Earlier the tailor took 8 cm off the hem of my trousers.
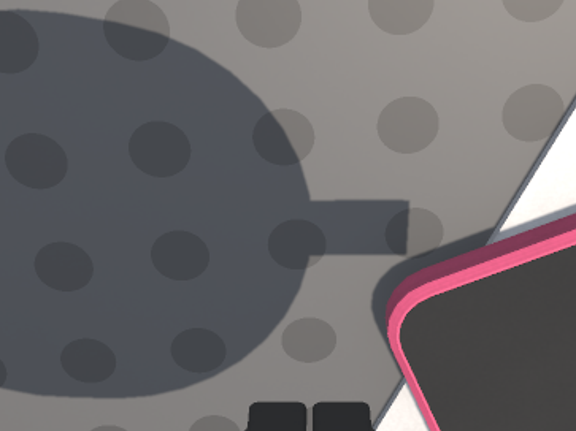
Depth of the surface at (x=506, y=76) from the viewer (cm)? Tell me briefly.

Somewhere near 15.1 cm.

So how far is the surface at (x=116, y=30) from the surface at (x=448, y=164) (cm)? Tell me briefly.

Just about 6.2 cm.

